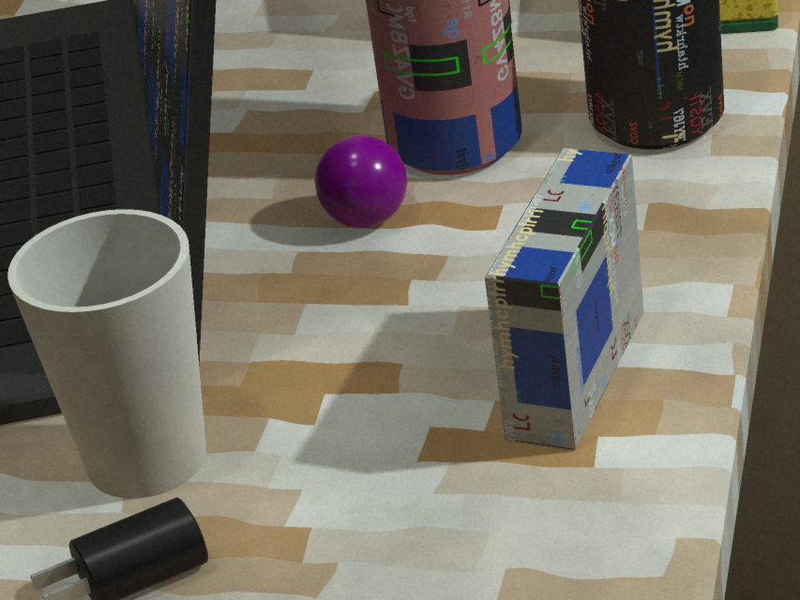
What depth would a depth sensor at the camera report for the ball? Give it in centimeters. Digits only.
94.9
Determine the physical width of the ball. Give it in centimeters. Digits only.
3.9
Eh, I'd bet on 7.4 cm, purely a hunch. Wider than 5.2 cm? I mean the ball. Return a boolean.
False
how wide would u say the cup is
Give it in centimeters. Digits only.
5.6
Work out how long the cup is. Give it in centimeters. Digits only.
10.6
